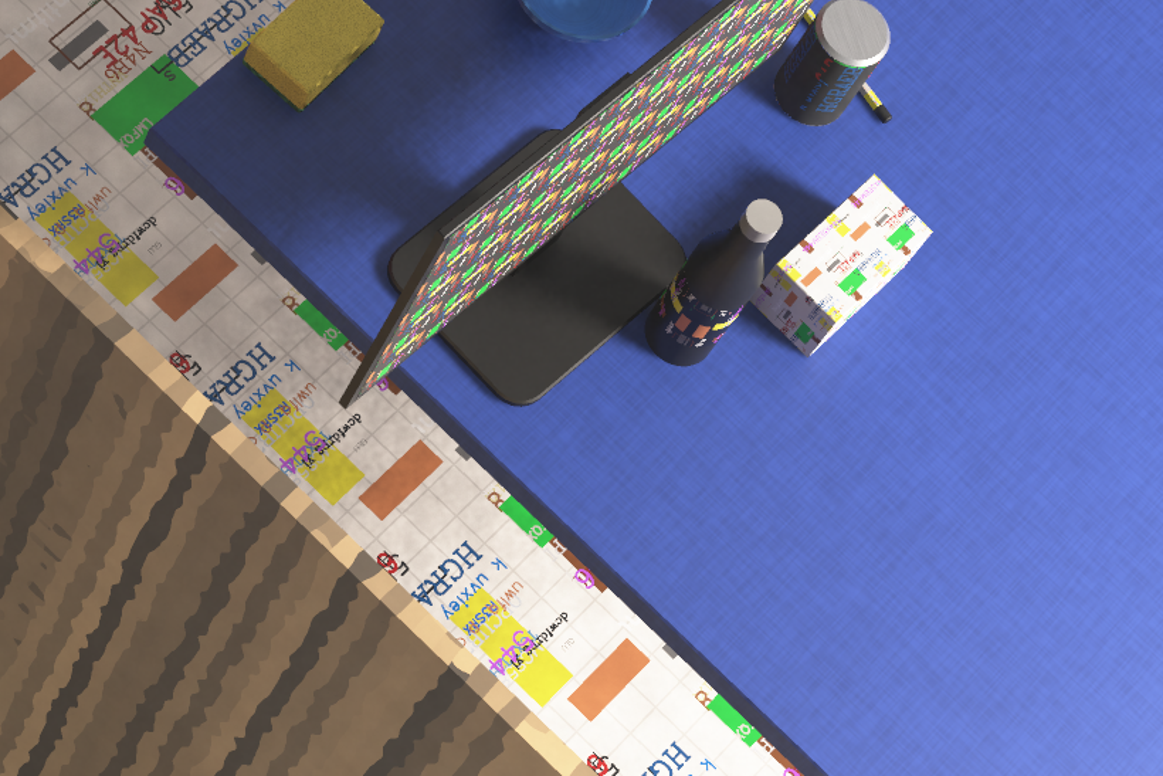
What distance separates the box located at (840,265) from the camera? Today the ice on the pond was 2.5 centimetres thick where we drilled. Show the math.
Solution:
True size ~ 14.7 cm
Edge pixels: (776, 326), (903, 205)
Size in pixels = sqrt((903 - 776)**2 + (326 - 205)**2) = 175 px
Focal length ~ 4230 px
Distance = focal length * true size / size in pixels = 4230 * 14.7 / 175 = 355.3 cm
